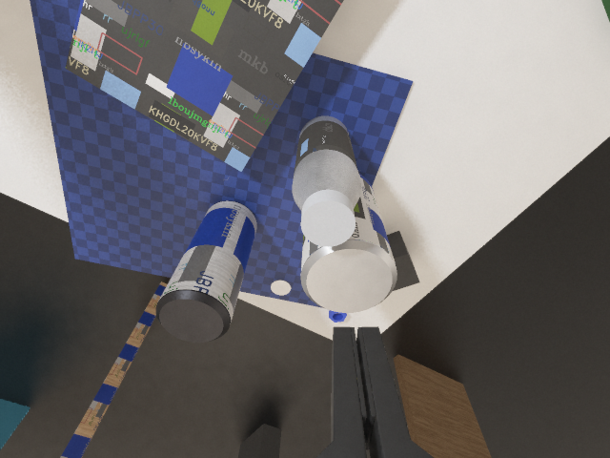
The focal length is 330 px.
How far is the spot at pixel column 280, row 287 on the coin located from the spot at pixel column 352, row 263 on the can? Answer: Close to 7.6 inches.
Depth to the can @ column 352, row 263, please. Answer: Estimated at 8.6 inches.
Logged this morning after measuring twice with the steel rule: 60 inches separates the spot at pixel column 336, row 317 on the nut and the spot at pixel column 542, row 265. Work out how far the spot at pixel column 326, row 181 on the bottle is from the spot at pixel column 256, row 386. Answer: 87.3 inches
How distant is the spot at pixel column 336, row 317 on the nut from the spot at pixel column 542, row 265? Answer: I'll go with the given 60 inches.
